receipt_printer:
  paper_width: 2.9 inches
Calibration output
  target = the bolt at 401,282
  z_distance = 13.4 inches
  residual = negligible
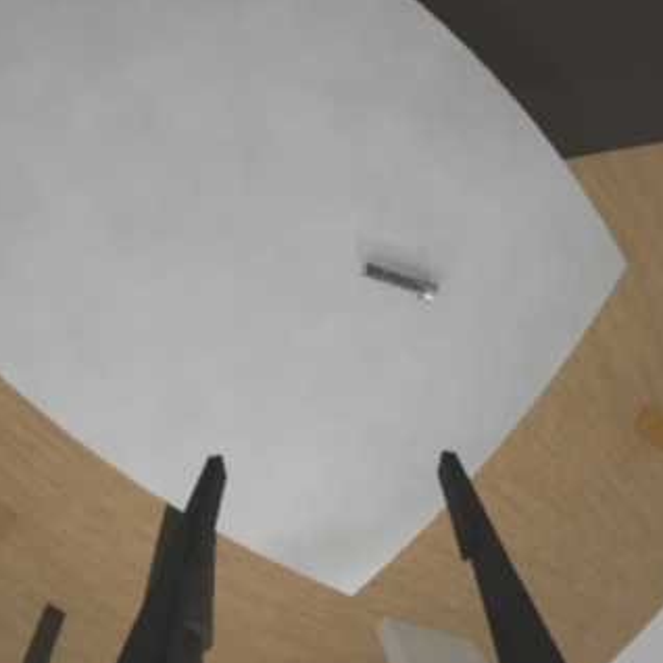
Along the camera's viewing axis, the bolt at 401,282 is 13.4 inches out.
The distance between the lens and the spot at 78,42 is 9.9 inches.
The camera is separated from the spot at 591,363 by 55.4 inches.
